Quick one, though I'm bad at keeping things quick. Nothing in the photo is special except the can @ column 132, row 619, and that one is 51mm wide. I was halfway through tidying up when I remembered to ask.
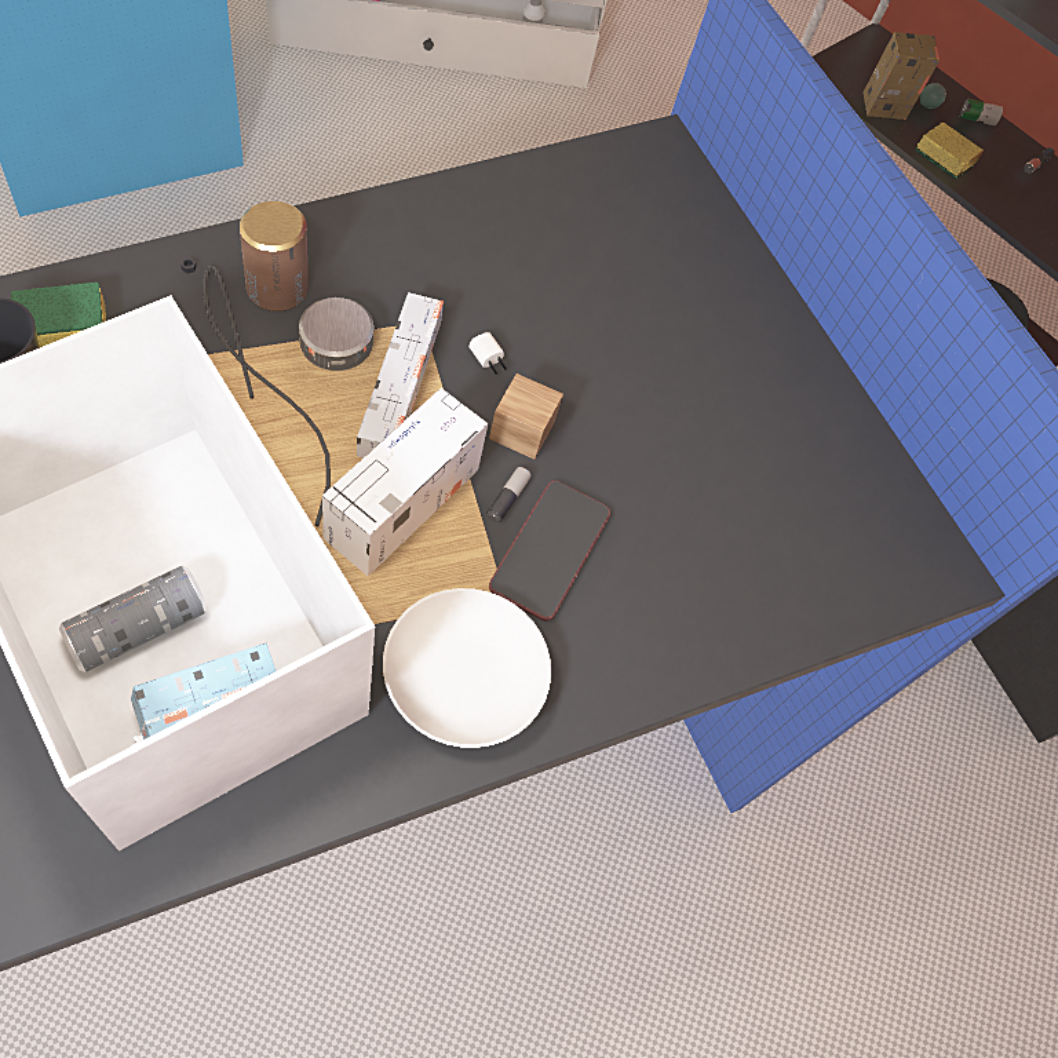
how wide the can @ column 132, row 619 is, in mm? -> 51mm
